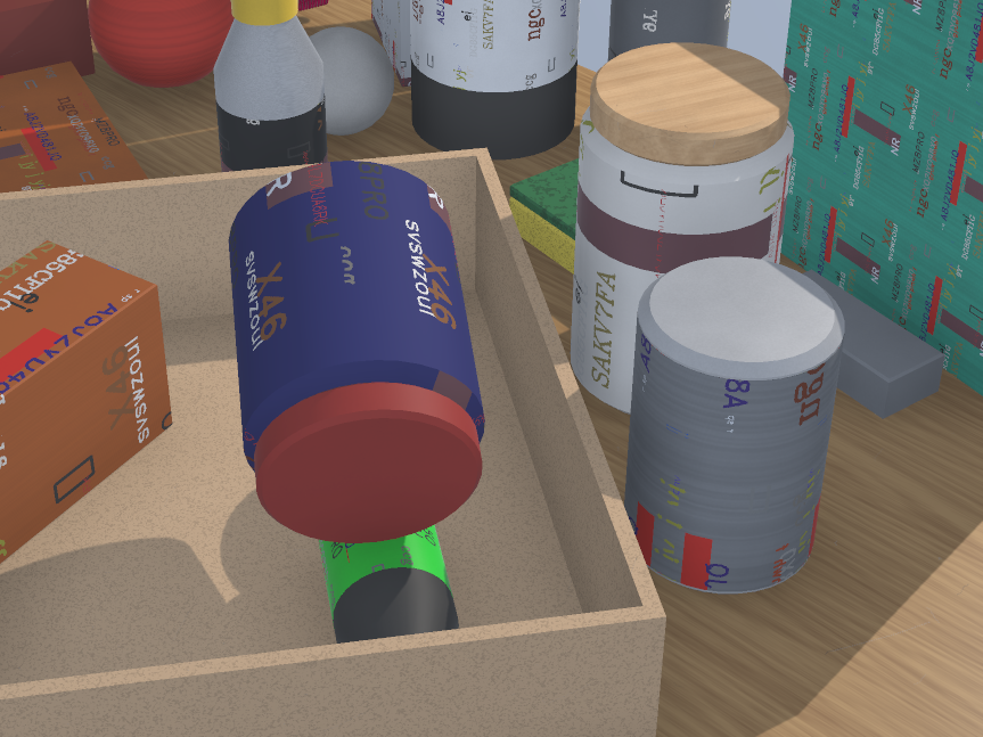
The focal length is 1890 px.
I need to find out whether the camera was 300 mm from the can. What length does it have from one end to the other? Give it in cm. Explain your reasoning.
Depth ~ 70.4 cm
Edge pixels: (722, 592), (745, 258)
Size in pixels = sqrt((745 - 722)**2 + (592 - 258)**2) = 335 px
Physical size = depth * size in pixels / focal length = 70.4 * 335 / 1890 = 12.5 cm
